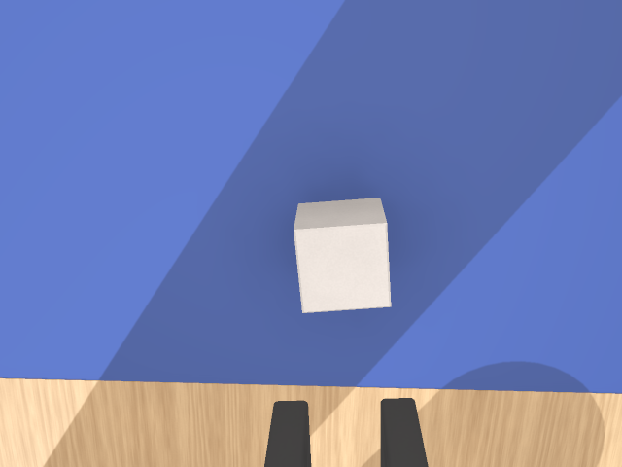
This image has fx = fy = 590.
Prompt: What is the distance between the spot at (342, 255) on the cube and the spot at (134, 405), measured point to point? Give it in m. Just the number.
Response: 0.127

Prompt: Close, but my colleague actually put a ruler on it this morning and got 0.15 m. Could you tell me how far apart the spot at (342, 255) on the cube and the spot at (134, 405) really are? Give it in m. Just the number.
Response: 0.15

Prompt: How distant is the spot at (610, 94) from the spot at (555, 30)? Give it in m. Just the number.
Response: 0.038

